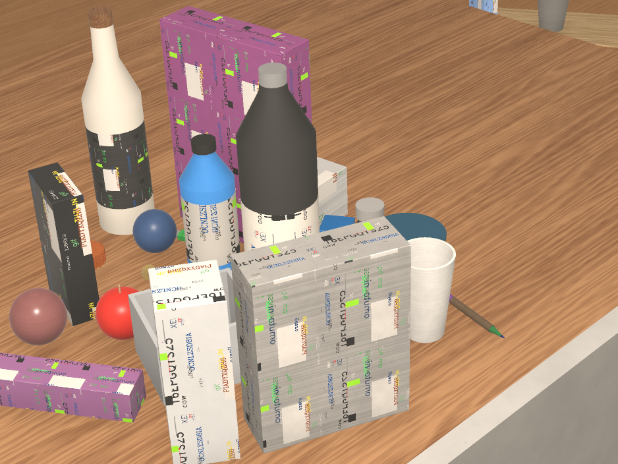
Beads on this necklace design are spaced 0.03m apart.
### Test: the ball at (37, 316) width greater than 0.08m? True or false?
false

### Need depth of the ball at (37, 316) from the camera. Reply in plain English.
The ball at (37, 316) has a depth from the camera of 1.36m.

